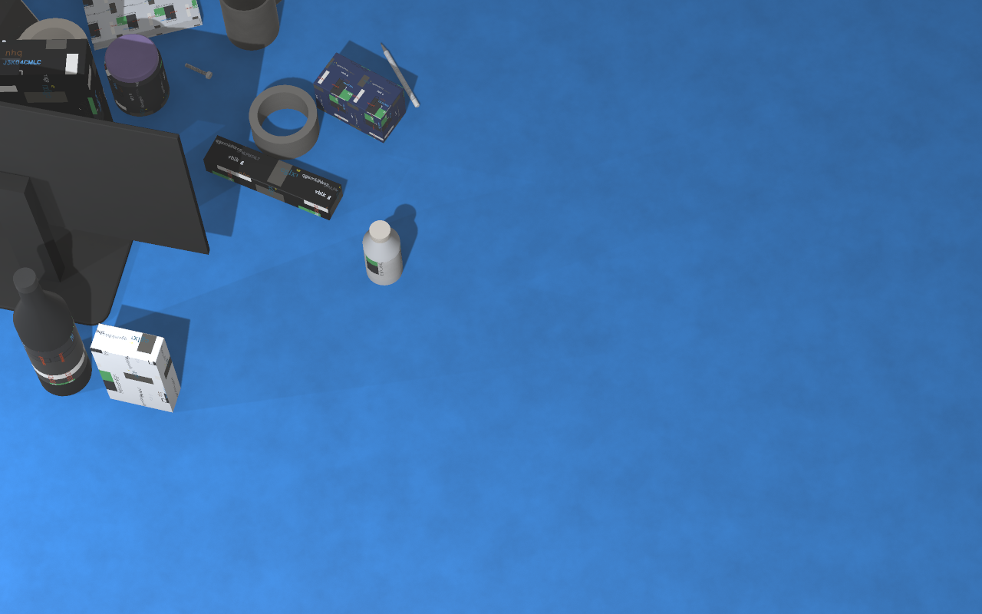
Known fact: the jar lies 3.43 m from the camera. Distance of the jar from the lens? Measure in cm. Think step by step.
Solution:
Distance ≈ 343.0 cm (as stated)
There's nothing to calculate: the depth is 343.0 cm.
